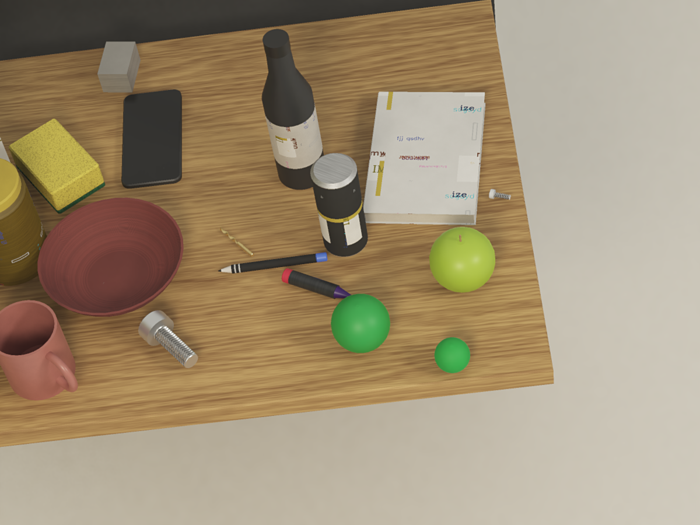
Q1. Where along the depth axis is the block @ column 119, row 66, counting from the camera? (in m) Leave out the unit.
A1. 2.17

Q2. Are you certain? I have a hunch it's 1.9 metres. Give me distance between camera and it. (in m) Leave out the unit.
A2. 2.17

